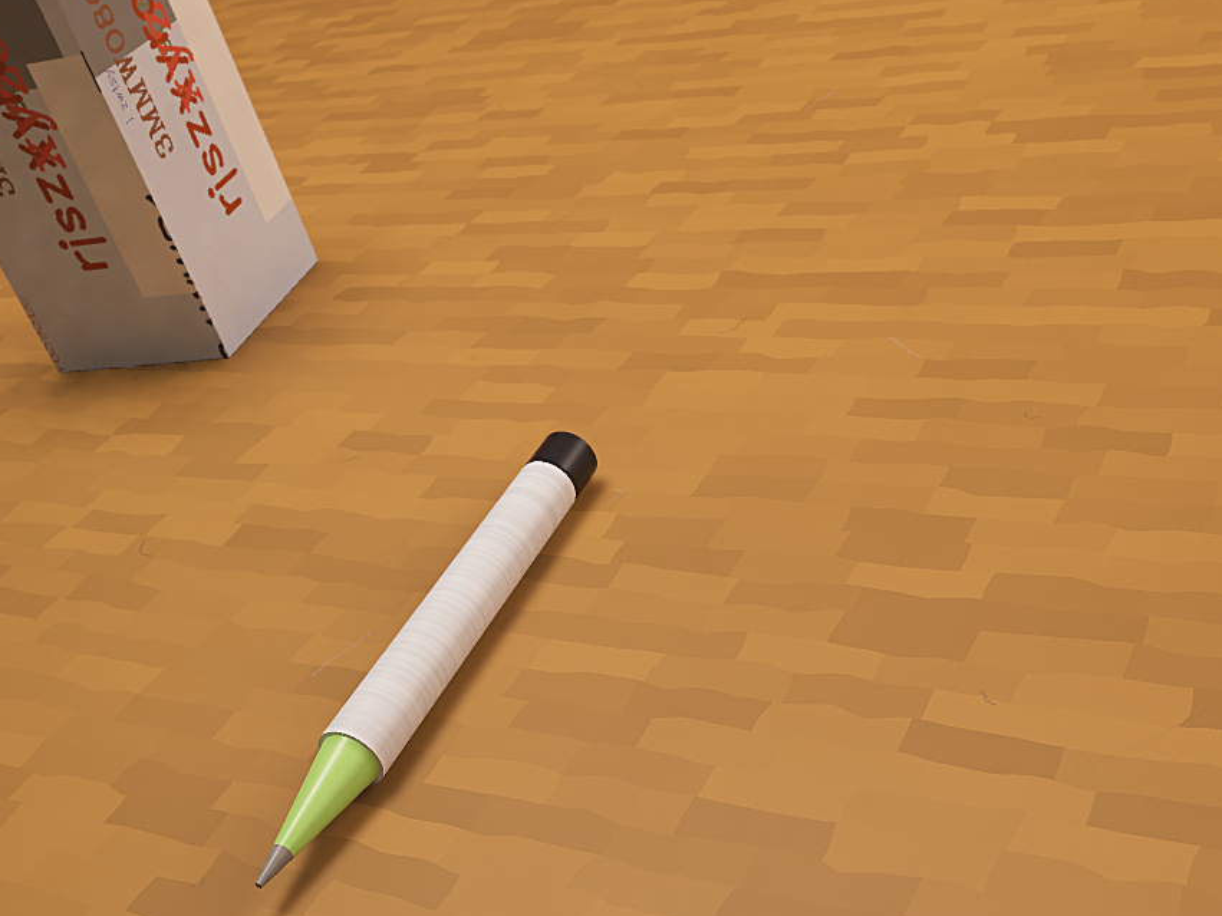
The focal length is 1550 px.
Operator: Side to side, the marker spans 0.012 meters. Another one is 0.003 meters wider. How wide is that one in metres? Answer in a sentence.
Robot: That would be 0.015 meters.
